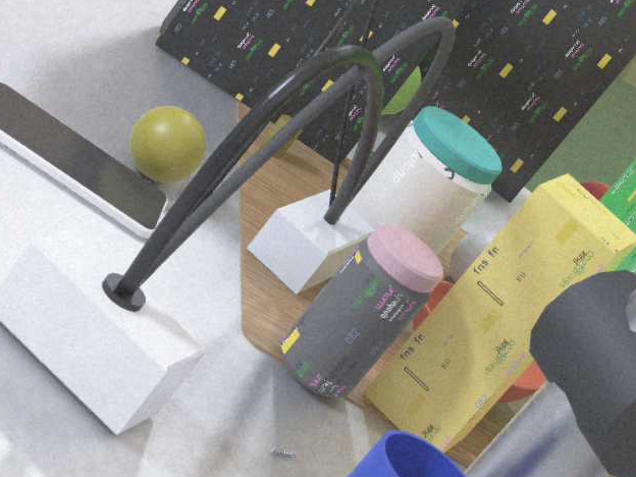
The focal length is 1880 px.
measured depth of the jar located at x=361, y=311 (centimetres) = 126
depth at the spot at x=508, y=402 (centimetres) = 143
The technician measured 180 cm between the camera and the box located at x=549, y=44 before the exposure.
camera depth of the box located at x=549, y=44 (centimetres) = 180
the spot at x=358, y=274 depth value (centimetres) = 124
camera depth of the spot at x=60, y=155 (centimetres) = 131
